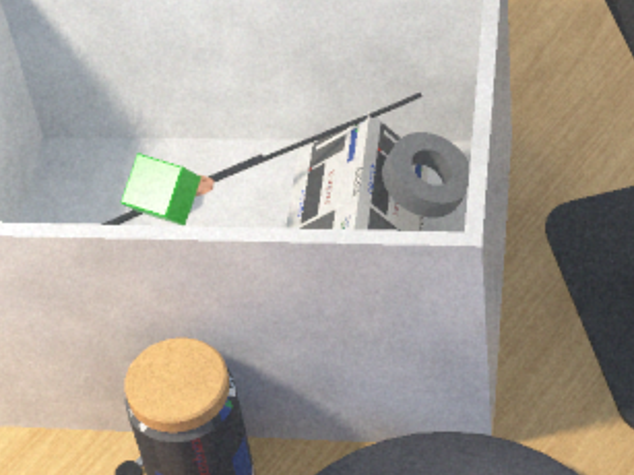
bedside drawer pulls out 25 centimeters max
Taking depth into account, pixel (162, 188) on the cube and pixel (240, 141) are 24.3 centimeters apart.
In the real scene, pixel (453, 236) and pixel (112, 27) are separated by 41.2 centimeters, point to point.
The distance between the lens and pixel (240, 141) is 149.8 centimeters.
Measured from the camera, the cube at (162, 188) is 126.3 centimeters away.
